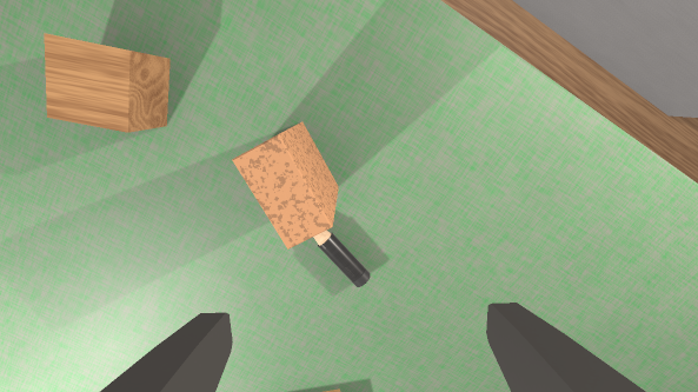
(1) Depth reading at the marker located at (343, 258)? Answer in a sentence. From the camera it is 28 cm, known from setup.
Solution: Along the camera's viewing axis, the marker located at (343, 258) is 28 cm out.
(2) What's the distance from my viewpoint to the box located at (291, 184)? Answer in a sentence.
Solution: The box located at (291, 184) sits 18.7 cm from the camera.
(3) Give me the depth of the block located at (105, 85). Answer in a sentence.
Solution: The block located at (105, 85) is at a depth of 21.6 cm.
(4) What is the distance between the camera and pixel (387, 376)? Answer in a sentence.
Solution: Pixel (387, 376) is at a depth of 32.7 cm.
